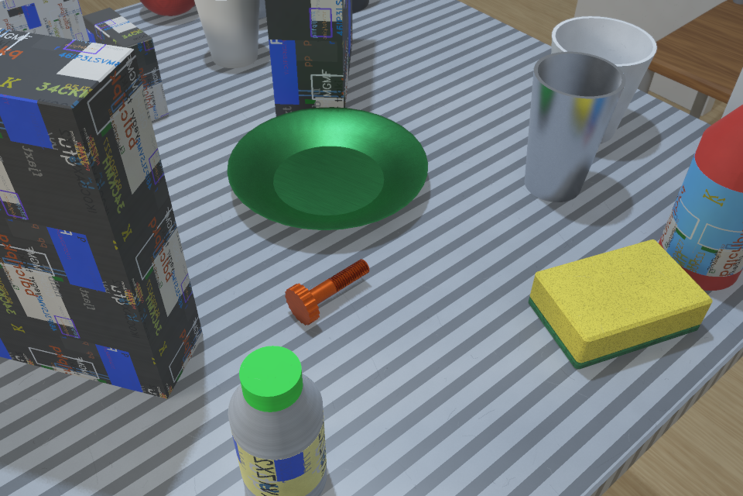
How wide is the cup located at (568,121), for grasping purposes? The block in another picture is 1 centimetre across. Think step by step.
Depth ≈ 54.8 cm
Edges: (530, 111), (600, 140)
Size in the image = √((600 − 530)² + (140 − 111)²) = 76 px
Focal length ≈ 710 px
Real size = depth × size in the image / focal length = 54.8 × 76 / 710 = 5.9 cm
